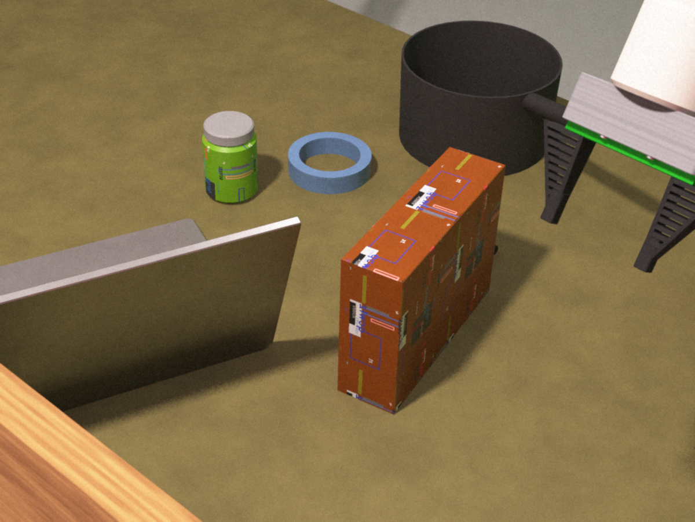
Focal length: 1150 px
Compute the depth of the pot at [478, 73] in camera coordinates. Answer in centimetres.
154.4 cm
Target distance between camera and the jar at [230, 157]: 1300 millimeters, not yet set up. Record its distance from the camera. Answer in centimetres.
131.5 cm
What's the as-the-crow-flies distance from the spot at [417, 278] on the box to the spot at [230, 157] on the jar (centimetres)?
37.6 cm
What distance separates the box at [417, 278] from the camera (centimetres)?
102.5 cm
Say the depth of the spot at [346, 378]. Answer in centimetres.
110.4 cm
